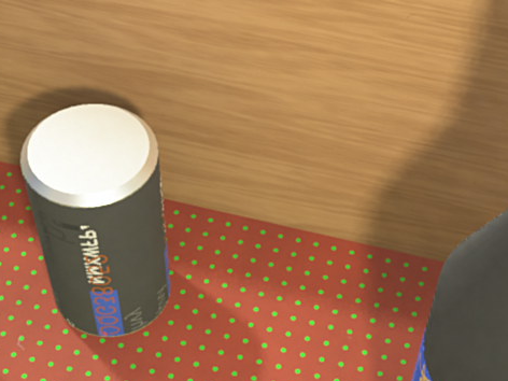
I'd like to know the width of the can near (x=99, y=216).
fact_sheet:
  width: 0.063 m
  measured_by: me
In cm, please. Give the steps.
True span ≈ 6.3 cm (as stated)
No estimate is needed, so the answer is 6.3 cm.
